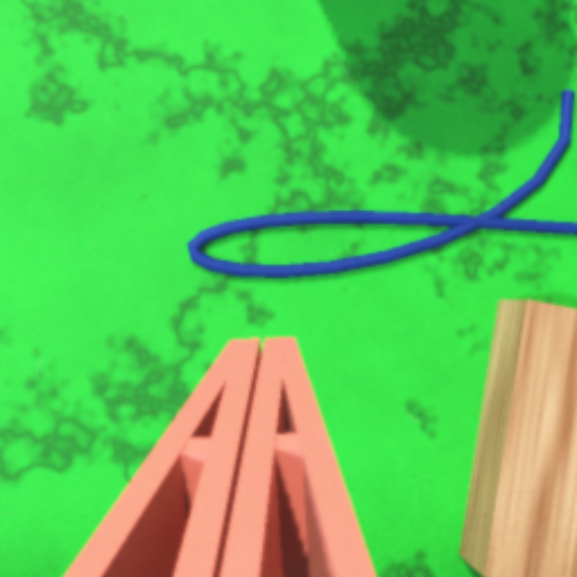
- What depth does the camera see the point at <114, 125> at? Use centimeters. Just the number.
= 30.7
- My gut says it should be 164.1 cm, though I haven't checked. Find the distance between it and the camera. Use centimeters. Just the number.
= 30.7
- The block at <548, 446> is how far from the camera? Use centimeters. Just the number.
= 29.3
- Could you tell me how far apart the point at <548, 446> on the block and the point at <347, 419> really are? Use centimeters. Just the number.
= 7
